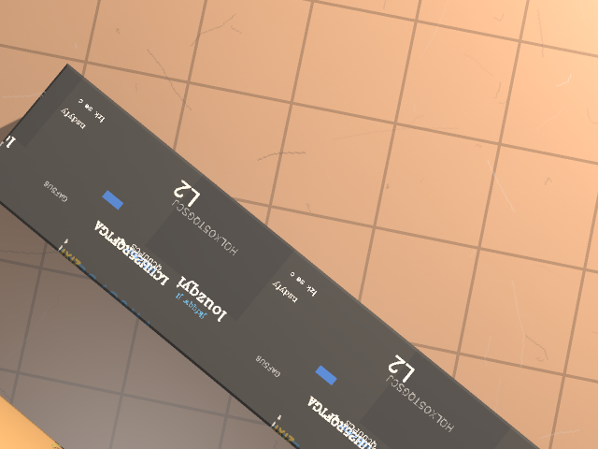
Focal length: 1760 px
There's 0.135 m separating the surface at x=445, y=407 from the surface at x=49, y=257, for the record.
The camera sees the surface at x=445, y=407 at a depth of 0.504 m.
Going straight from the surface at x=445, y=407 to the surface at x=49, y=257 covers 0.135 m.
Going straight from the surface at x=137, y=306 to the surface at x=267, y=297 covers 0.038 m.
